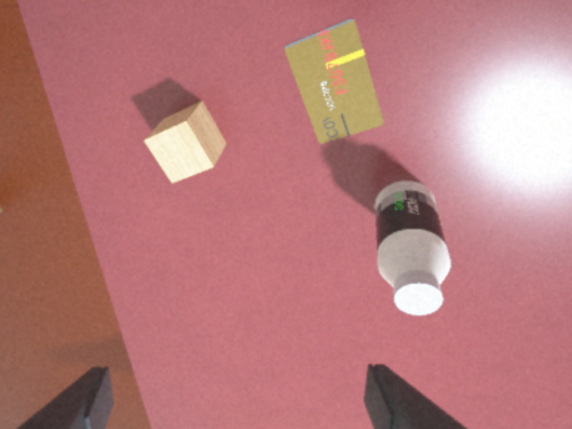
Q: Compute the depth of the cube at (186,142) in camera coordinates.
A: 33.5 cm
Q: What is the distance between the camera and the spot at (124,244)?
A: 47.4 cm
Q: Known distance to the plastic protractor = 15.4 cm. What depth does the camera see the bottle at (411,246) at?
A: 31.4 cm
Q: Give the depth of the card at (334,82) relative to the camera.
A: 33.7 cm
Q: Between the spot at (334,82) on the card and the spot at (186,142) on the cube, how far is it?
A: 12.5 cm
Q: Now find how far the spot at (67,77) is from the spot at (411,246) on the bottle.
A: 32.4 cm
